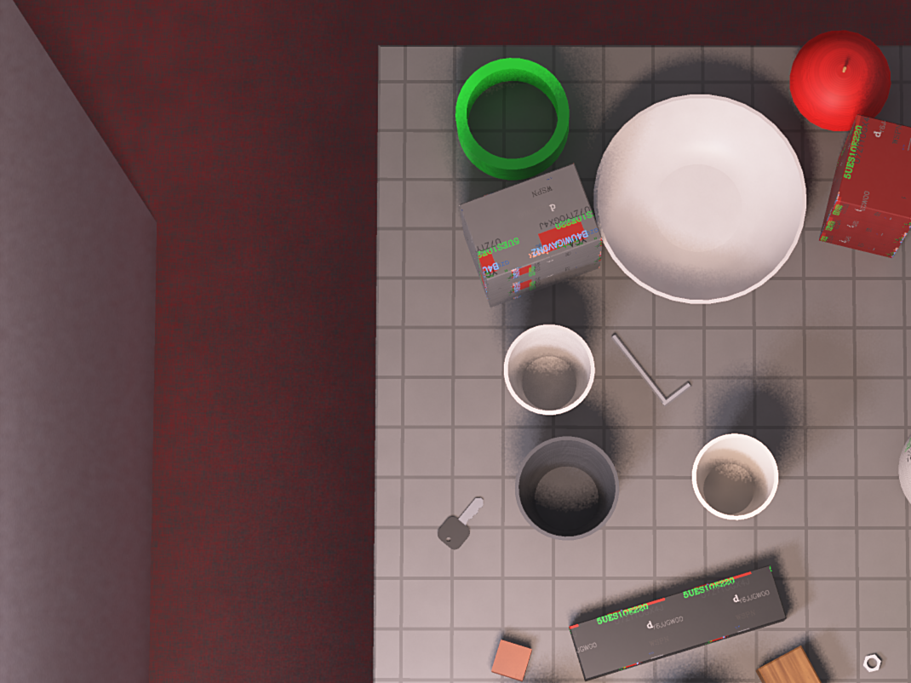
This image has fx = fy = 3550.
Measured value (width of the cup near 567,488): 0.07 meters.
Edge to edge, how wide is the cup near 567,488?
Using the given value, 0.07 meters.
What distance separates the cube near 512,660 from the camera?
It's 2.43 meters away.
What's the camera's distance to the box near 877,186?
It's 2.34 meters away.
